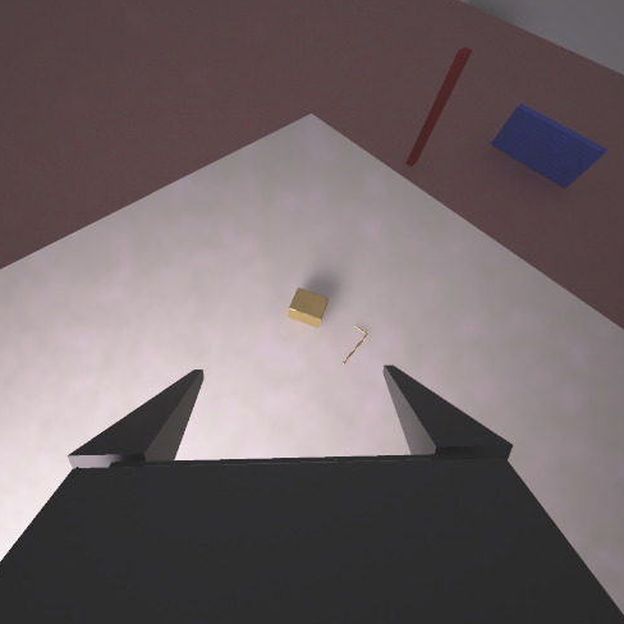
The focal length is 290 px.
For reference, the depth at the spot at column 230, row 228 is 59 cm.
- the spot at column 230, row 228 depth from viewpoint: 59 cm.
